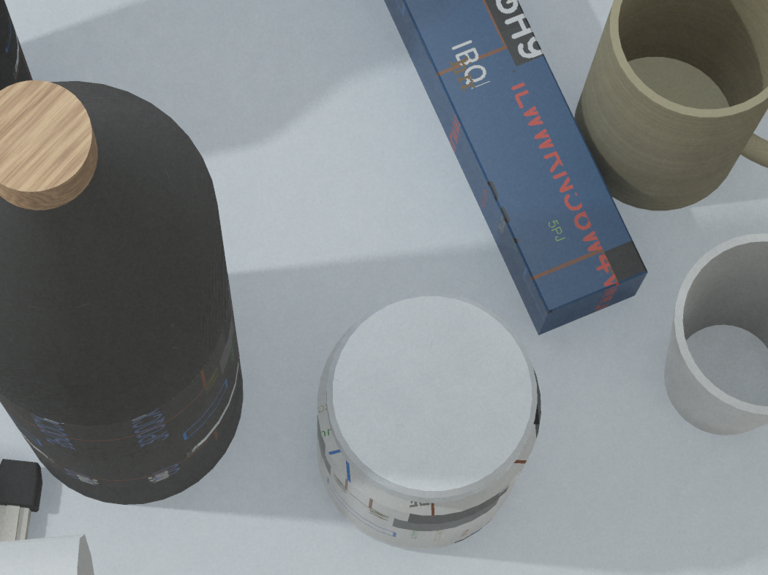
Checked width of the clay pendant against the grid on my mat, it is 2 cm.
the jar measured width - 7.7 cm
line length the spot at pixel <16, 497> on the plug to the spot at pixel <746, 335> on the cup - 29.1 cm
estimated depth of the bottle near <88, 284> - 59.5 cm
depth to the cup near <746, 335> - 85.6 cm
